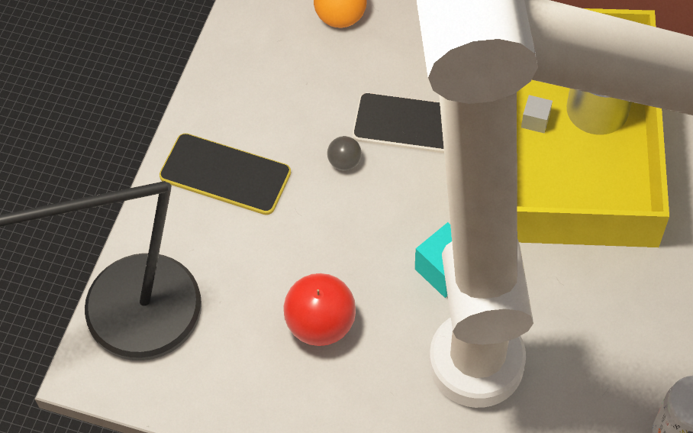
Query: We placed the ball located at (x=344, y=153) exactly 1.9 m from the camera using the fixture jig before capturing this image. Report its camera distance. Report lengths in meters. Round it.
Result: 1.9 m
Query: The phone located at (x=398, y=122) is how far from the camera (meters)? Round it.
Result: roughly 2 m
